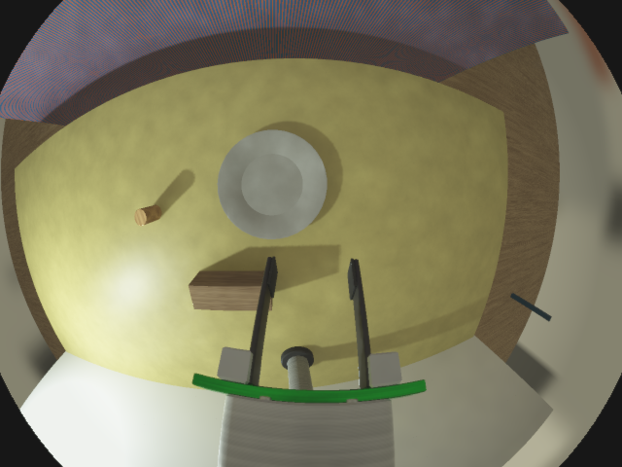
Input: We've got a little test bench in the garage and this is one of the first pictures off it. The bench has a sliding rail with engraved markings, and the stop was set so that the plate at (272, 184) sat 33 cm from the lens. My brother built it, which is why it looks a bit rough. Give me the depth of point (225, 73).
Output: Depth: 27.2 cm.
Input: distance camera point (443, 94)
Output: 32.9 cm from the camera.
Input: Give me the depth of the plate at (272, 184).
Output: According to the information above, 33 cm.
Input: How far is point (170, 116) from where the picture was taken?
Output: The camera is 27.5 cm from point (170, 116).
